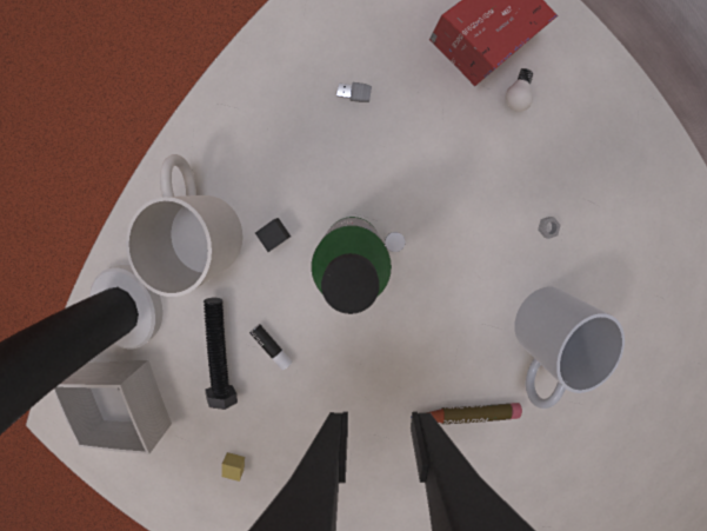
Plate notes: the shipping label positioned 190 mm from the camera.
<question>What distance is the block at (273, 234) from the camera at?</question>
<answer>323 mm</answer>
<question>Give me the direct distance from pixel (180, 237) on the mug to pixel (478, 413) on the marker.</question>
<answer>354 mm</answer>
